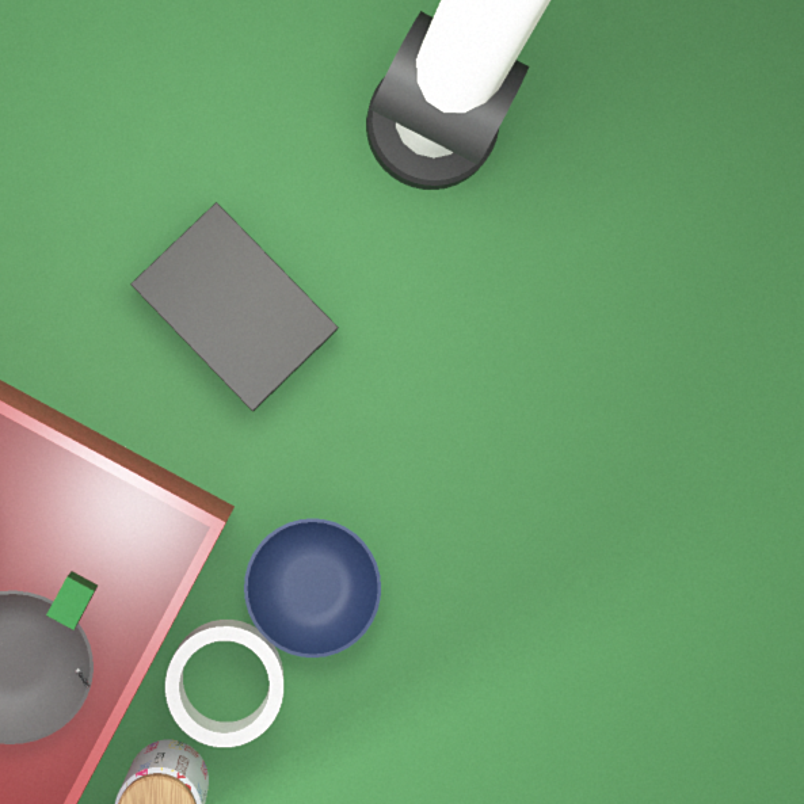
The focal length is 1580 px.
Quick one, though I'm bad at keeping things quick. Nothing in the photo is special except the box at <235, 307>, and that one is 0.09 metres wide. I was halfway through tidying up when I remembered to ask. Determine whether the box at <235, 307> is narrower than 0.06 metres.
No
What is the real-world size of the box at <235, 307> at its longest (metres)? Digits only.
0.13
